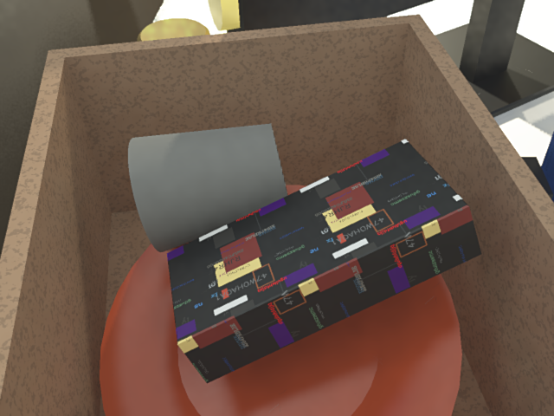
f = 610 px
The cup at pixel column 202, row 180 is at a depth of 0.377 m.
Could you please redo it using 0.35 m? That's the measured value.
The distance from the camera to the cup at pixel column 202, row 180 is 0.35 m.
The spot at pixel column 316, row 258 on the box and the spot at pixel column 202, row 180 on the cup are 0.085 m apart.
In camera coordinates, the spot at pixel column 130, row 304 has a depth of 0.39 m.
